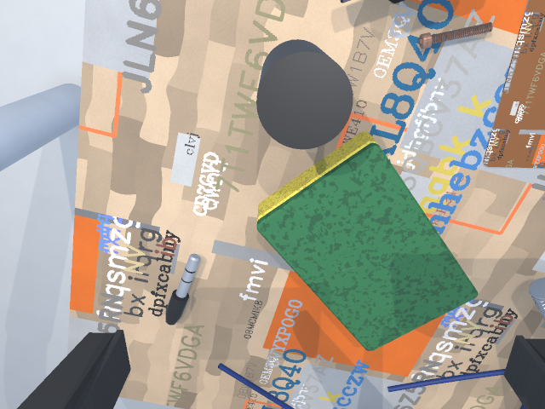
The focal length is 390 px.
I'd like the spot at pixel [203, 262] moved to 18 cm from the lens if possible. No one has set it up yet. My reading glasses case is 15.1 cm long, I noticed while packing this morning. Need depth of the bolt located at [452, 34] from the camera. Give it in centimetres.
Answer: 17
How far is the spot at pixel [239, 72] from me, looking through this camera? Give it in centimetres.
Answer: 18.2
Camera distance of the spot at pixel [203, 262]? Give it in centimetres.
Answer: 23
